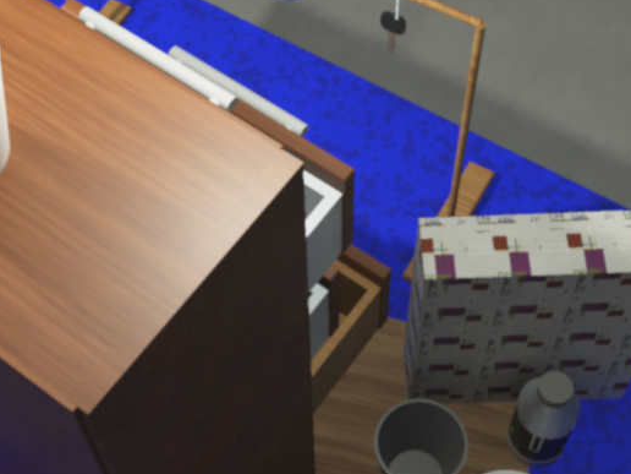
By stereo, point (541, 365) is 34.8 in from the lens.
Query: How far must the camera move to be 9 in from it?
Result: 25.8 in
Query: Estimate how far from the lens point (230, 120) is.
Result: about 20.5 in
